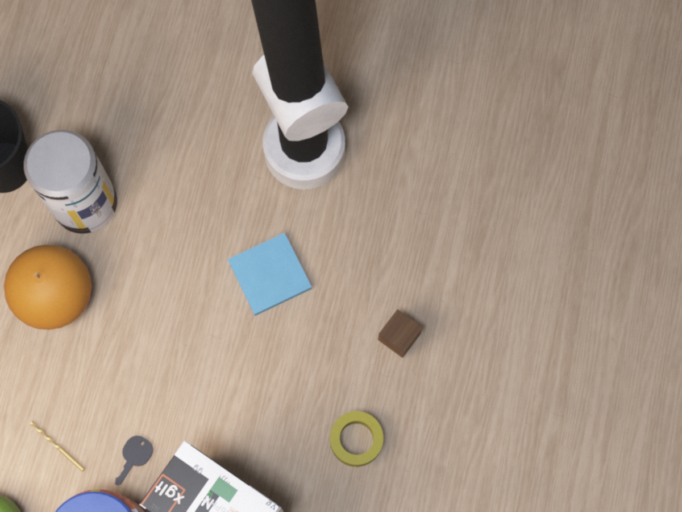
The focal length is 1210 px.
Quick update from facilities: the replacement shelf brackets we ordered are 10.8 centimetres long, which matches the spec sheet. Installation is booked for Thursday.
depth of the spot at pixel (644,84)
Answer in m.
1.262 m
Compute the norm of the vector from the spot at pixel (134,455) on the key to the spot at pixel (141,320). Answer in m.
0.133 m
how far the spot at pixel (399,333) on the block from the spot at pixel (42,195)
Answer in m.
0.358 m
